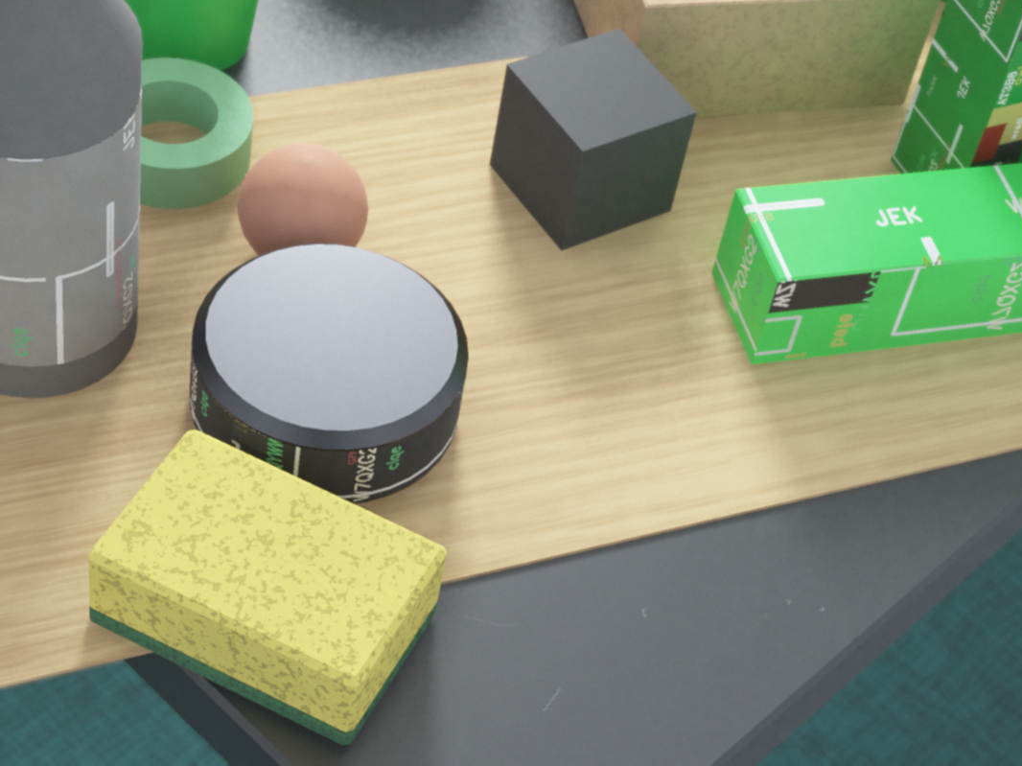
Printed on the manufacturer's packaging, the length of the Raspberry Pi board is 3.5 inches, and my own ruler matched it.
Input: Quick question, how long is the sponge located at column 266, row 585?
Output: around 3.6 inches
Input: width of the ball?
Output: 1.6 inches or so.
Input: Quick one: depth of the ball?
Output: 28.5 inches, roughly.
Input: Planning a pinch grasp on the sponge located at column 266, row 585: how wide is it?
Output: Something like 2.5 inches.
